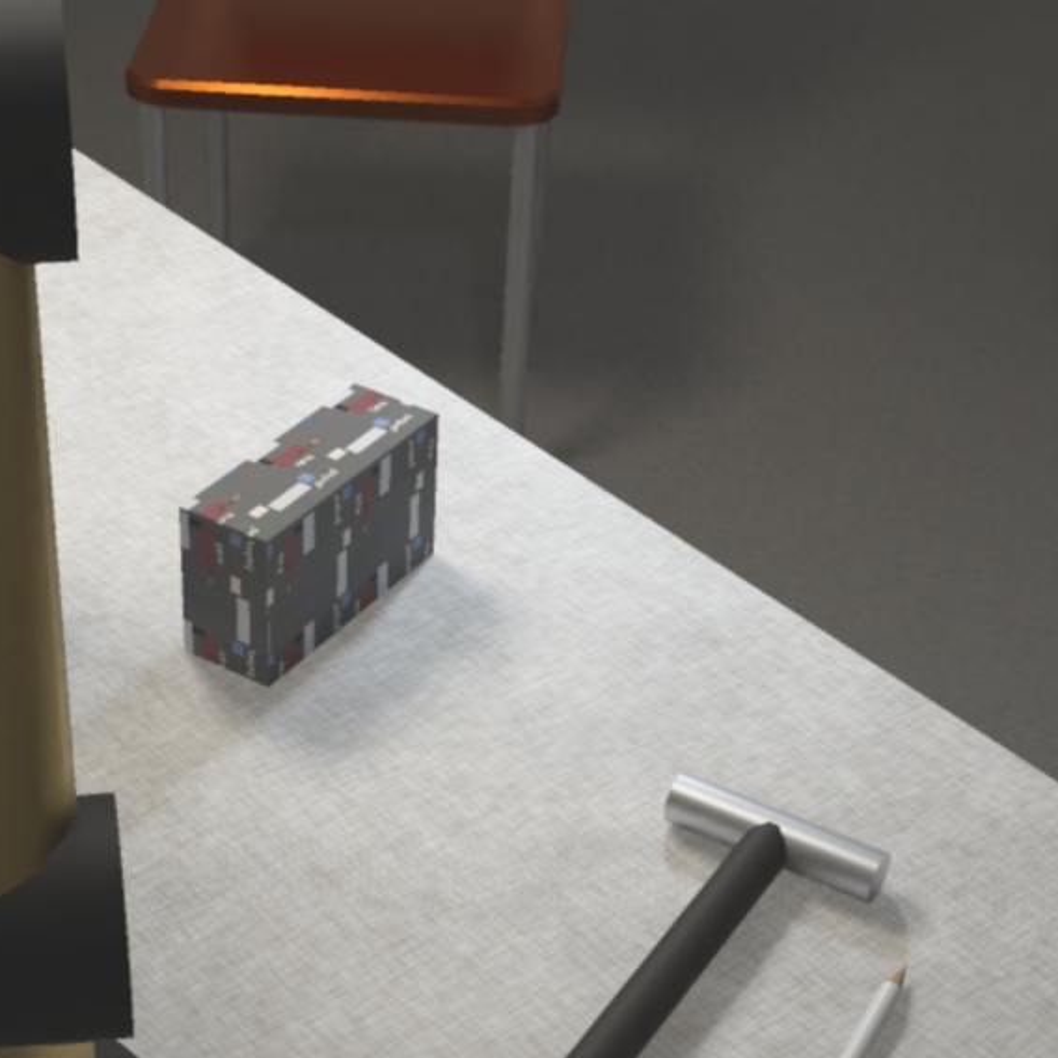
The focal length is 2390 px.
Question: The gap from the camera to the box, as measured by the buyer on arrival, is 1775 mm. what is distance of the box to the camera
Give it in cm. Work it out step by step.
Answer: Distance: about 177.5 cm (as stated)
Answer: 177.5 cm
